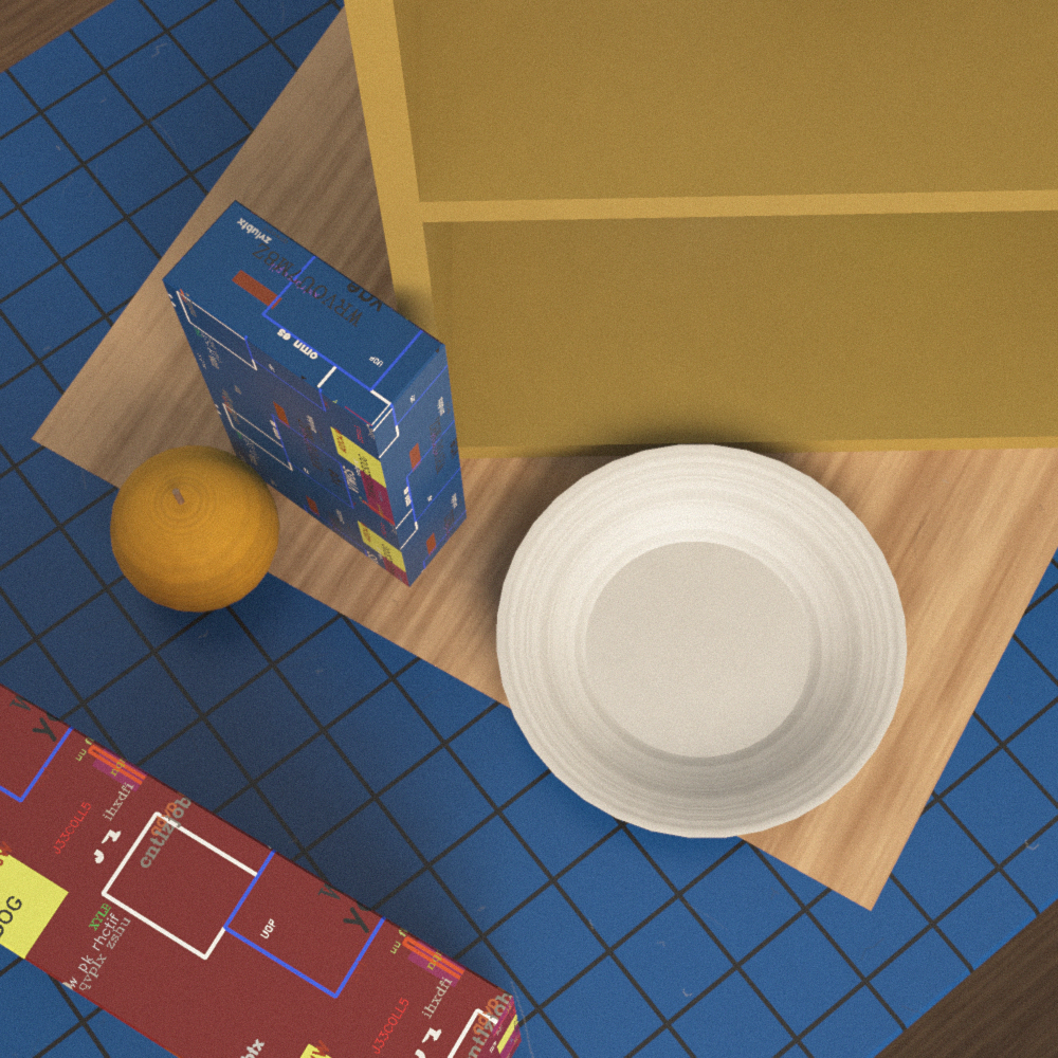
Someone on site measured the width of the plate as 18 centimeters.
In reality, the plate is 18 centimeters wide.
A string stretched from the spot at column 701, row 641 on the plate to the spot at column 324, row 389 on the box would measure 24 centimeters.
